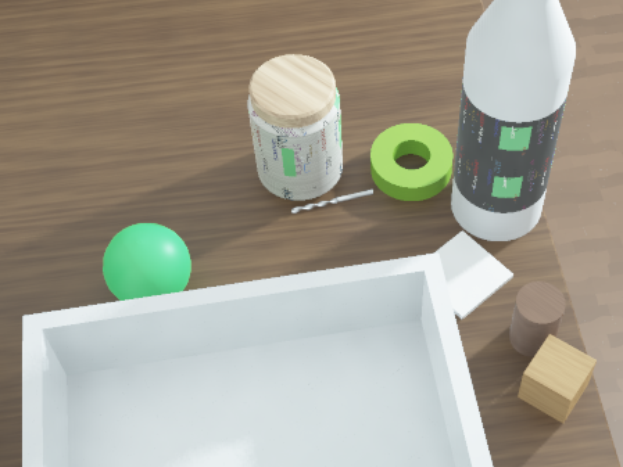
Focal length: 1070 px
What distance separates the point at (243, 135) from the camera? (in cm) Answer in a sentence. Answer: The z-distance from the camera to the point at (243, 135) is 95 cm.
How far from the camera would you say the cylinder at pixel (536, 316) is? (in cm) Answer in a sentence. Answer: Measured from the camera, the cylinder at pixel (536, 316) is 77.2 cm away.
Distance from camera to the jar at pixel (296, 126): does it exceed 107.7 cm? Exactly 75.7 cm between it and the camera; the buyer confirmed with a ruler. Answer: No
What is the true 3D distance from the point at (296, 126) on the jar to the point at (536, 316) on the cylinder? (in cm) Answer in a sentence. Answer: The point at (296, 126) on the jar and the point at (536, 316) on the cylinder are 21.3 cm apart.
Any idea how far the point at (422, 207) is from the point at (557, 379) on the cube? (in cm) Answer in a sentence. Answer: Going straight from the point at (557, 379) on the cube to the point at (422, 207) covers 18.8 cm.
